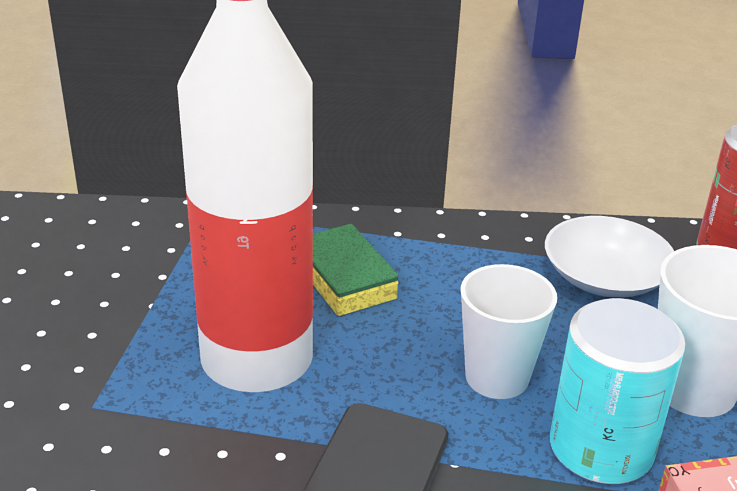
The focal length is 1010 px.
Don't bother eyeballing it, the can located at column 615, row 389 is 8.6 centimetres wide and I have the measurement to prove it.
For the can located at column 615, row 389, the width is 8.6 centimetres.
